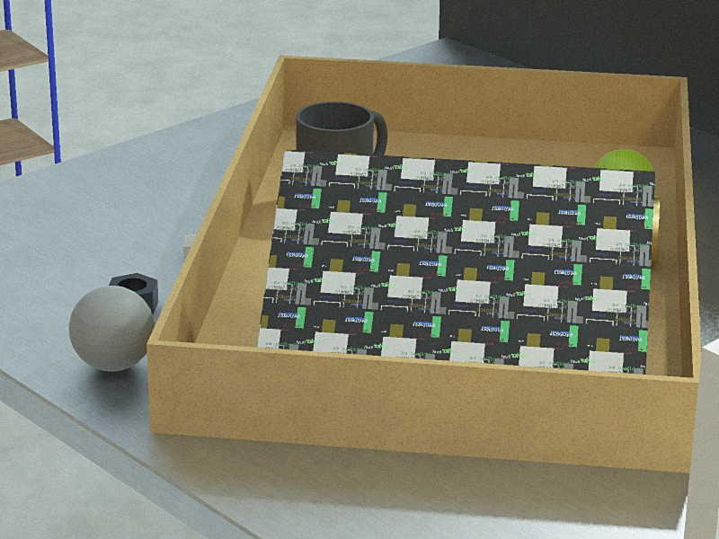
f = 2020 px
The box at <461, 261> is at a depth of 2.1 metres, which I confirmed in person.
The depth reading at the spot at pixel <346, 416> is 2 metres.
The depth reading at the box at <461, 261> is 2.1 metres.
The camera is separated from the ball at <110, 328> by 2.1 metres.
